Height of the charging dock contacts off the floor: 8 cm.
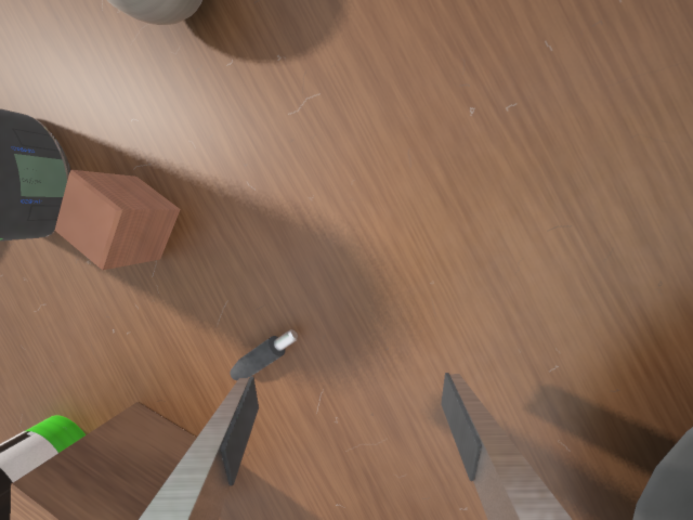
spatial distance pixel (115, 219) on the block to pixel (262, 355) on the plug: 8 cm.
